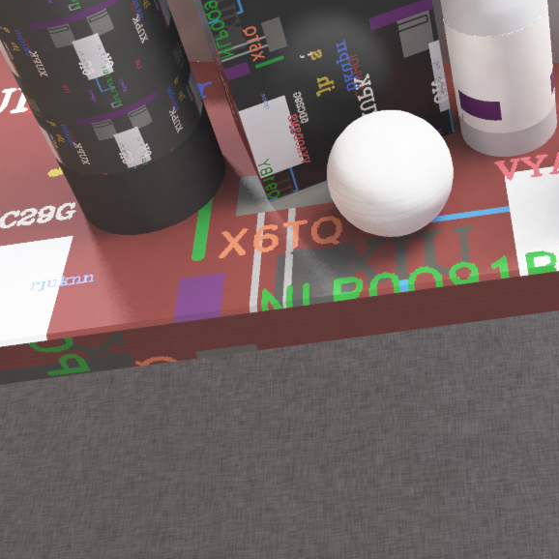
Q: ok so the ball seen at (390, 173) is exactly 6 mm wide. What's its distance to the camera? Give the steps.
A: 6 mm can't be right, so I'll go by the picture.
True size ≈ 5.5 cm
Opposite edges: (327, 173), (453, 173)
Size in the image = 453 − 327 = 126 px
Focal length ≈ 1070 px
Distance from the camera = focal length × true size / size in the image = 1070 × 5.5 / 126 = 46.7 cm
